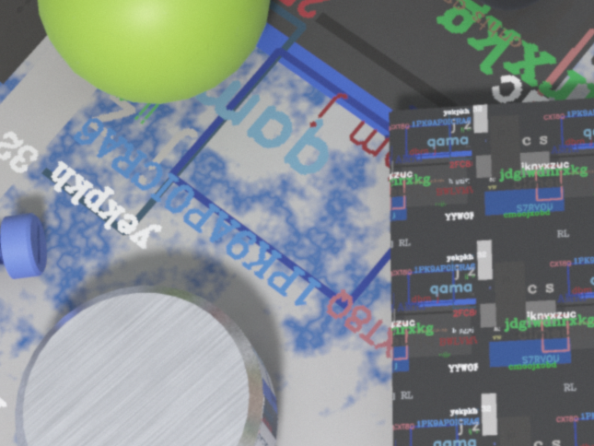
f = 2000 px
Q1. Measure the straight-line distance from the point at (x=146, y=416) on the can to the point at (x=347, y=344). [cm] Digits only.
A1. 7.9

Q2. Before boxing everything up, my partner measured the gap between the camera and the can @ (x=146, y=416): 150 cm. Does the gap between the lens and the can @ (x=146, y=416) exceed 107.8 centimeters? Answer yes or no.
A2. Yes.

